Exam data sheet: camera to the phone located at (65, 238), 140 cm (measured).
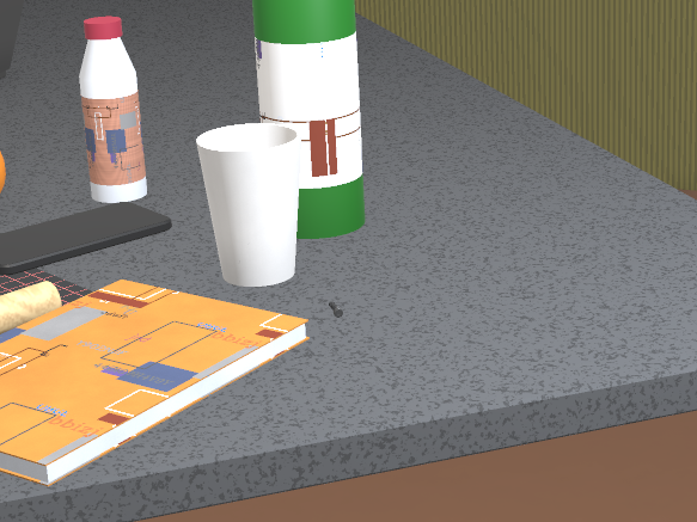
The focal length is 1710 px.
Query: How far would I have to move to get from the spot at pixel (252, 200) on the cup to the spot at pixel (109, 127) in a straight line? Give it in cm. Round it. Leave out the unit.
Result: 27
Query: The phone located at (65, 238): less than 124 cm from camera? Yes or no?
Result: no
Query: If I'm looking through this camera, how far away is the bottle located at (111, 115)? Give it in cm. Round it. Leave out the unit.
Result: 149
